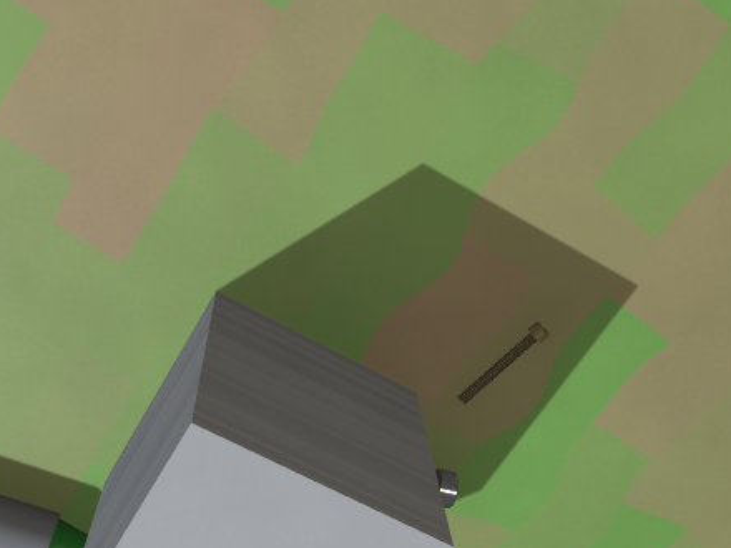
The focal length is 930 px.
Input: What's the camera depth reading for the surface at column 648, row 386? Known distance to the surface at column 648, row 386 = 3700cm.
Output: That 3700cm doesn't fit this picture. I'd estimate 24.2cm.
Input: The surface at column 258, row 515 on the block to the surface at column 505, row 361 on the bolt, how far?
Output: approximately 8.2cm
